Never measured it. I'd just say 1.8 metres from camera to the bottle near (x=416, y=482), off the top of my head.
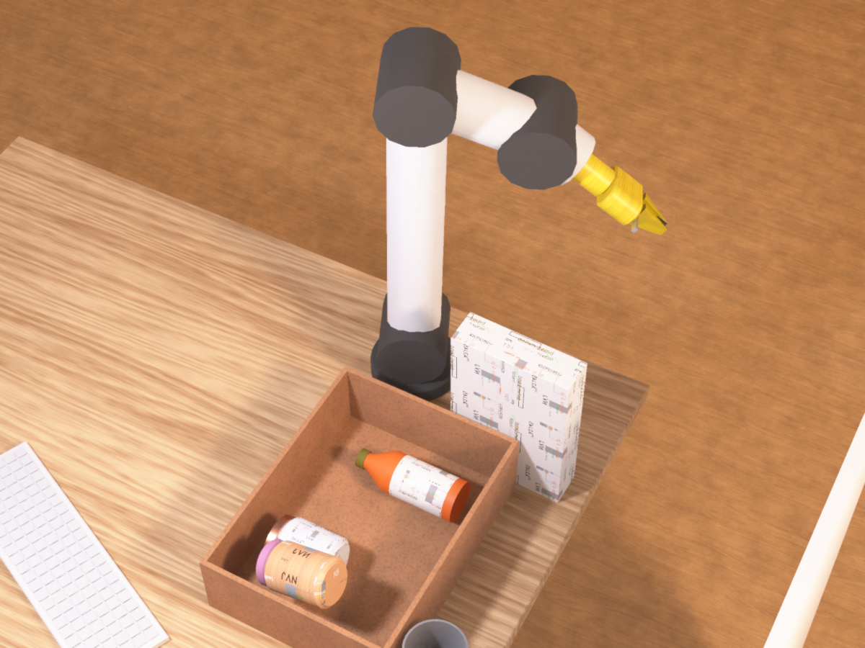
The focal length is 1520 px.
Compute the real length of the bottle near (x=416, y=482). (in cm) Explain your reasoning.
Depth ≈ 230.5 cm
Opposite edges: (357, 455), (464, 504)
Apparent span = √((464 - 357)² + (504 - 455)²) = 118 px
True span = depth · apparent span / focal length = 230.5 · 118 / 1520 = 17.9 cm
